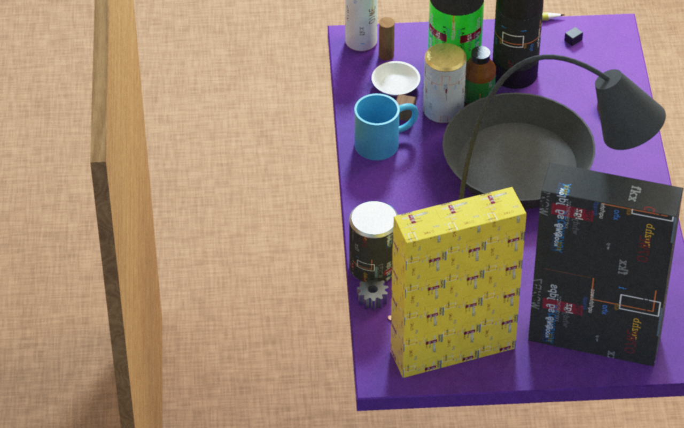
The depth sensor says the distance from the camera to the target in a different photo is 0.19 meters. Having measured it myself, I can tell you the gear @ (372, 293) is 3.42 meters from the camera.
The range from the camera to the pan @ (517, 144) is 3.66 meters.
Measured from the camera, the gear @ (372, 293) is 3.42 meters away.
